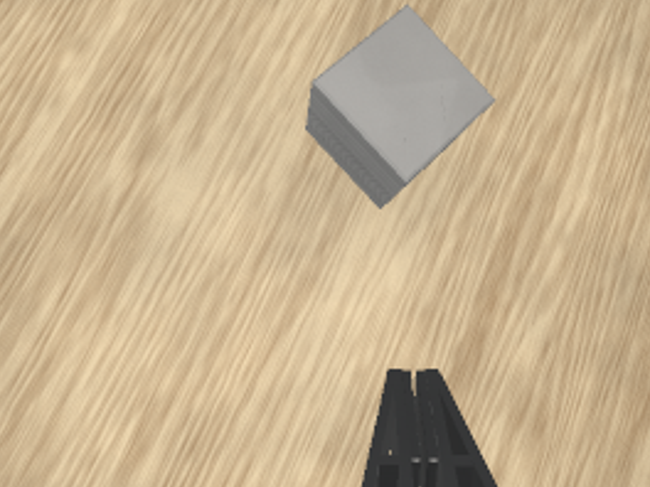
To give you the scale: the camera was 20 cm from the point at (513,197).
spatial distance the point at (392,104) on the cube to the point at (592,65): 12.3 cm.
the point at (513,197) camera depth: 20 cm.
